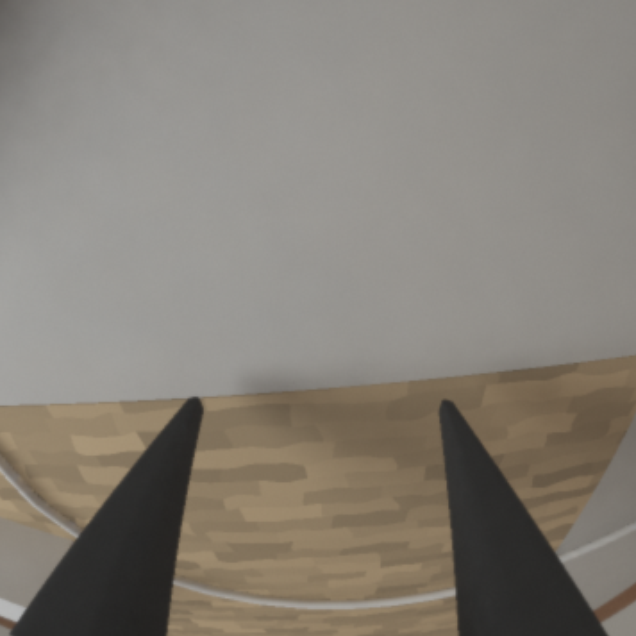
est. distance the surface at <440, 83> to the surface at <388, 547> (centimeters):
19.2
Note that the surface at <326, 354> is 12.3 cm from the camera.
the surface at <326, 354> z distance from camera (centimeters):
12.3
